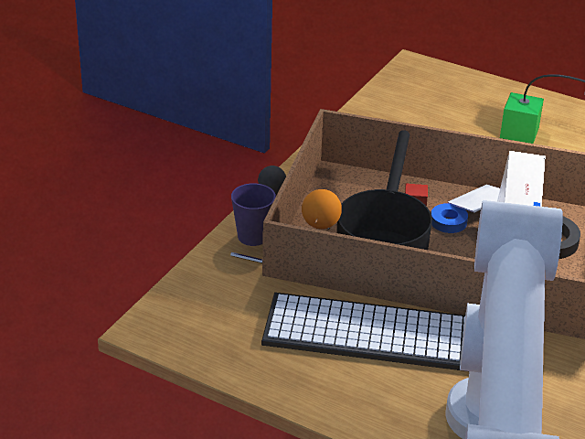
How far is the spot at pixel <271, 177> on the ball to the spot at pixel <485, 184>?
I'd say 0.43 metres.
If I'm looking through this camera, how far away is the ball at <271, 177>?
2.44 metres.
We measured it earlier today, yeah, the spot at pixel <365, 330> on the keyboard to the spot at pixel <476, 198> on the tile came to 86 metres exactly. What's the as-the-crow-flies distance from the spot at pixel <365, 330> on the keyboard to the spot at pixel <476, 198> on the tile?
I think there's been a mix-up: it looks like 0.43 metres, not 86 metres.
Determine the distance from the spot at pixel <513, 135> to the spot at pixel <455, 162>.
It comes to 0.22 metres.
